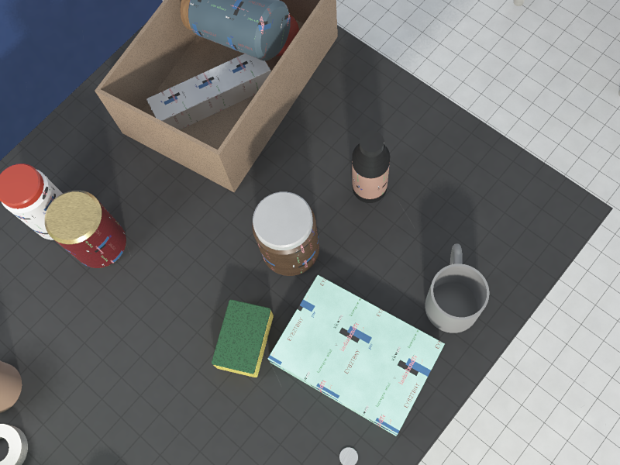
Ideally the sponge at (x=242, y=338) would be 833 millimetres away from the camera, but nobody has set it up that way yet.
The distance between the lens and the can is 880 millimetres.
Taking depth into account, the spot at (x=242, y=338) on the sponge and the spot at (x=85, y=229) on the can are 241 millimetres apart.
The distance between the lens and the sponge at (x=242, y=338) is 895 millimetres.
